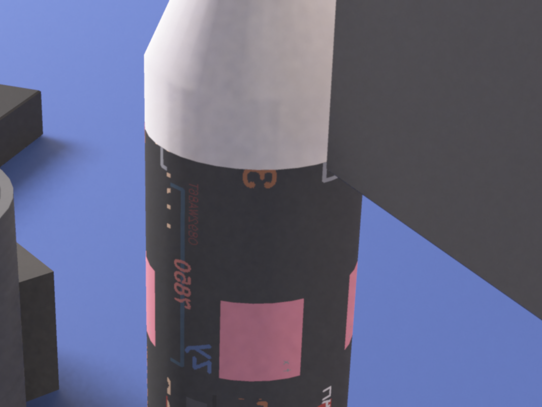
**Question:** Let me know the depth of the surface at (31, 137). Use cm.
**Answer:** Around 60.1 centimetres.

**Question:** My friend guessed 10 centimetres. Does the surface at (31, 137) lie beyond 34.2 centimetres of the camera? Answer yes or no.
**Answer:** yes

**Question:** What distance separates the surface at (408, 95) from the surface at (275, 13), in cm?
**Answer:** About 5.3 centimetres.

